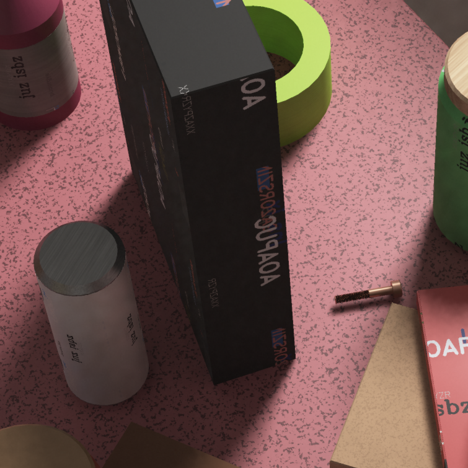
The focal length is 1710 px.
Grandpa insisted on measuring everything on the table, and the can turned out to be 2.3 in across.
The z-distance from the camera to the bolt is 49.8 in.
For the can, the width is 2.3 in.
